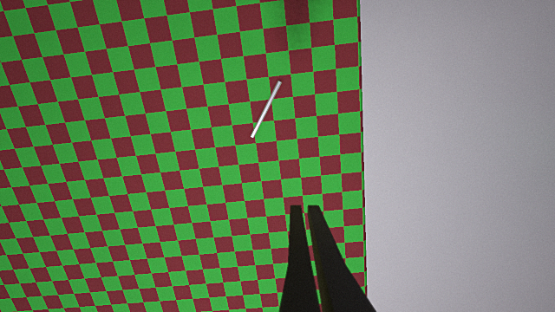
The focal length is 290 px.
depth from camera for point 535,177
About 0.981 m.
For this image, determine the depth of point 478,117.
About 0.925 m.
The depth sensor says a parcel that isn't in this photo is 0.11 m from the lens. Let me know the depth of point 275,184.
About 0.259 m.
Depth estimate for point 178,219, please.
About 0.273 m.
